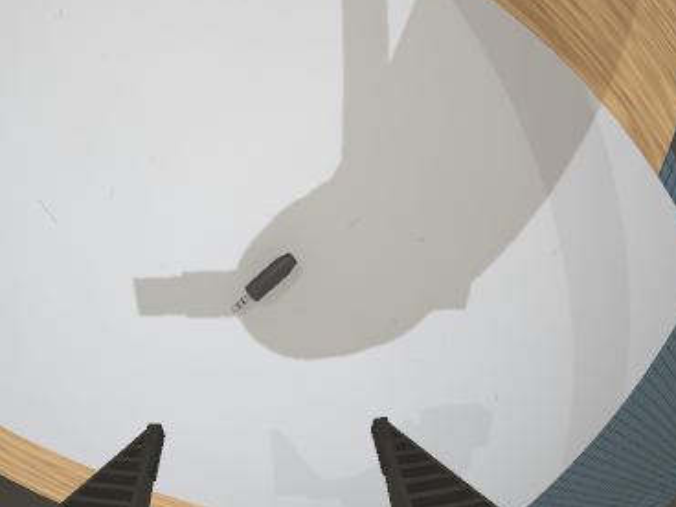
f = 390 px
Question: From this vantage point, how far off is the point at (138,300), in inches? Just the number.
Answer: 7.5

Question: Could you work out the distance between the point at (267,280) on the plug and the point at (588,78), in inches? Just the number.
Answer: 9.2

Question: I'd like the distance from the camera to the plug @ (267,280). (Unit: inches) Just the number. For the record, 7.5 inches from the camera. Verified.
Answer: 7.5

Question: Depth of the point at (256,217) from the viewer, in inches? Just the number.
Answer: 7.5

